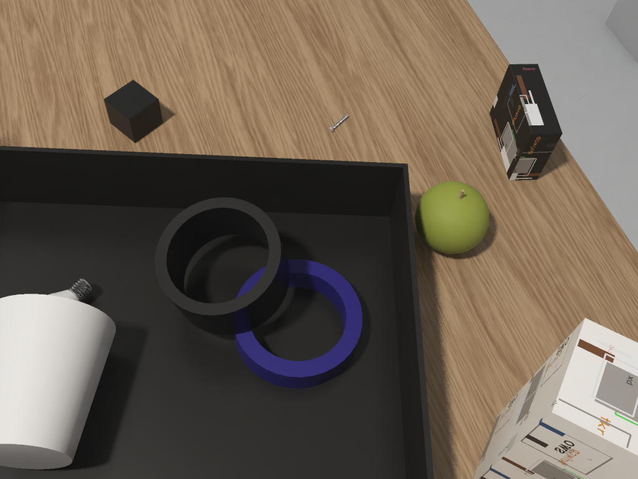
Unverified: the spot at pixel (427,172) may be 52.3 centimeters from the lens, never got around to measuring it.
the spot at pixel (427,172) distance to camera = 66 centimeters.
